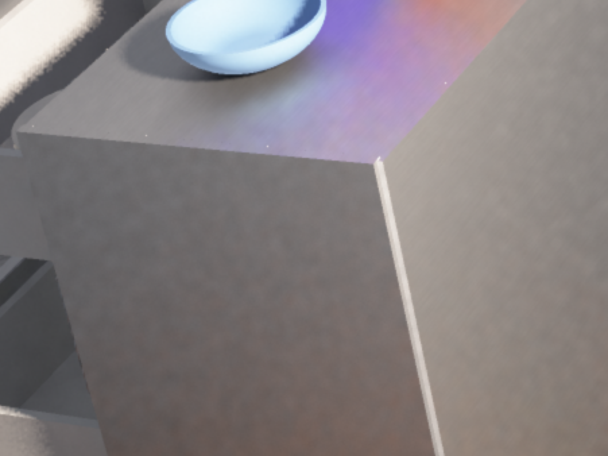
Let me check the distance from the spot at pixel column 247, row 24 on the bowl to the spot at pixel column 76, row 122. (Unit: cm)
around 13 cm

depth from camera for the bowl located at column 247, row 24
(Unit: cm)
around 166 cm

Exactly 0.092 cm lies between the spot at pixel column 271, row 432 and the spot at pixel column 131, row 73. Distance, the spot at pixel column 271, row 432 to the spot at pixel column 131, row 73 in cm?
That 0.092 cm doesn't fit this picture. I'd estimate 23 cm.

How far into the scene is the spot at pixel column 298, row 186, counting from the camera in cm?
around 153 cm

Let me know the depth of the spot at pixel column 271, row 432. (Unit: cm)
around 165 cm

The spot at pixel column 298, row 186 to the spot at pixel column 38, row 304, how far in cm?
around 44 cm

